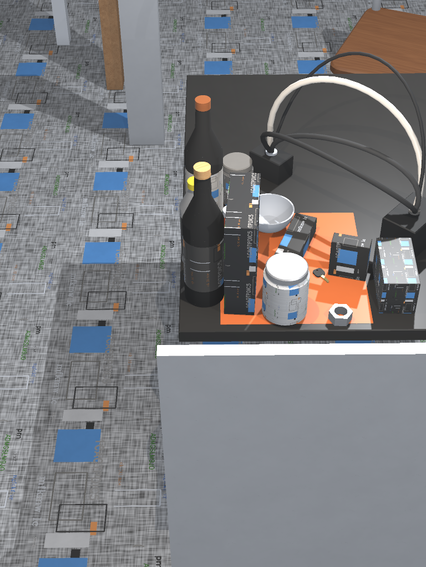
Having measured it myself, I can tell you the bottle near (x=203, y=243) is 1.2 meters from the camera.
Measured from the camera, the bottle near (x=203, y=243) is 1.2 meters away.
